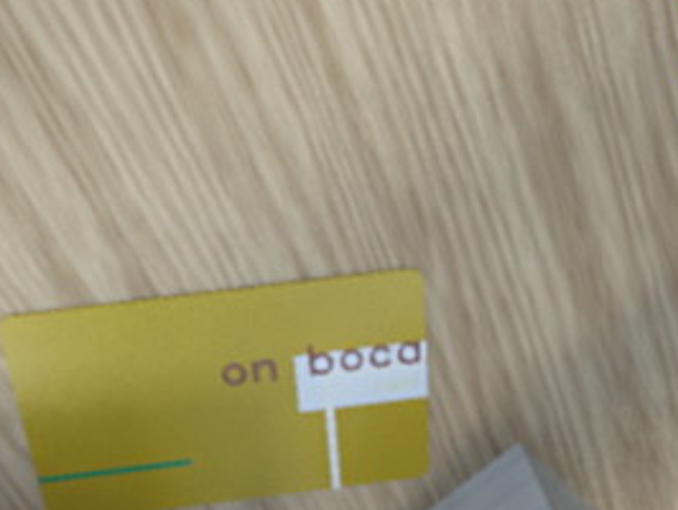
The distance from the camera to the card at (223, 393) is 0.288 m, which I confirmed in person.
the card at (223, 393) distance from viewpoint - 0.288 m
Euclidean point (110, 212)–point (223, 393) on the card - 0.065 m
